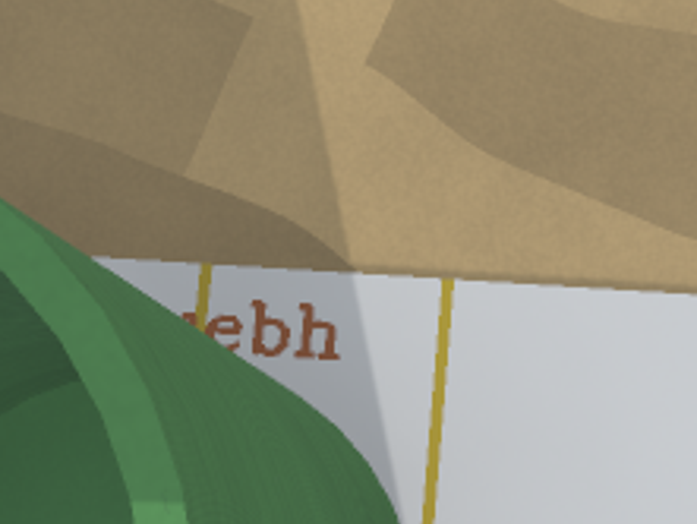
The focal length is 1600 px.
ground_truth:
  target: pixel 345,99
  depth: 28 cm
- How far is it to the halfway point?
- 14 cm.
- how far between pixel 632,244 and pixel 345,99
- 5.6 cm.
